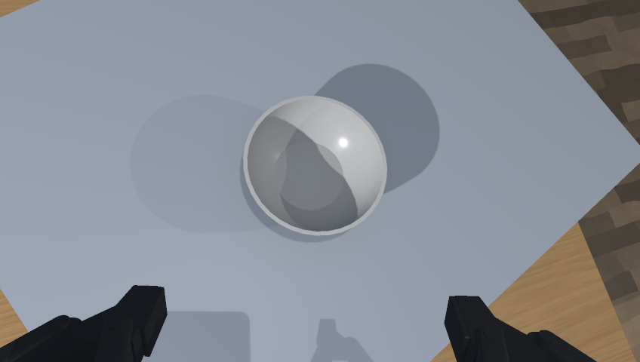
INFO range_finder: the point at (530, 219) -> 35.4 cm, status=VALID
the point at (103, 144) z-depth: 30.5 cm
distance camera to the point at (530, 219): 35.4 cm
